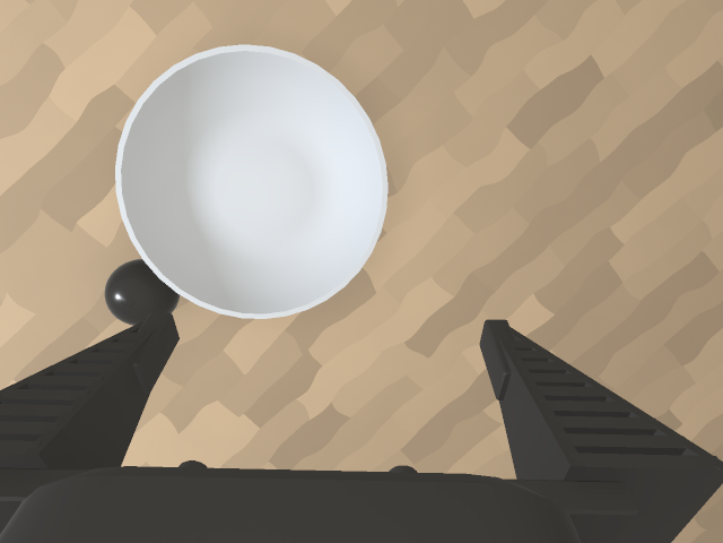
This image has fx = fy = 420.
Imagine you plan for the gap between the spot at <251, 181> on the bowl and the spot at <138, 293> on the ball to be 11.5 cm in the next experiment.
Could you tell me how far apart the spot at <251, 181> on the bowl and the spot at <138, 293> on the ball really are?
9 cm
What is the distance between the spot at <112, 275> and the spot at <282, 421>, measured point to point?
14.4 cm
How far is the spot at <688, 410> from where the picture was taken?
31.5 cm
